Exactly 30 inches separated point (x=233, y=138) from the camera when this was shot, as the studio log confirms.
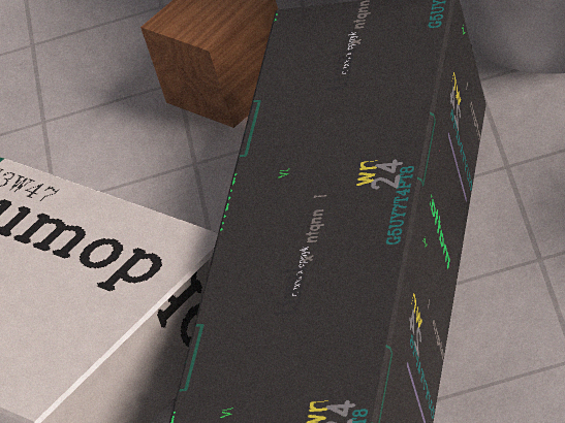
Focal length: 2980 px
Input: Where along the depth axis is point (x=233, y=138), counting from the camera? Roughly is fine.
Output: 30 inches
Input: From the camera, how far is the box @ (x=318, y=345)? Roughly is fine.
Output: 25 inches
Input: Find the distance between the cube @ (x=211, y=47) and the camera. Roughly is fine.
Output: 30 inches
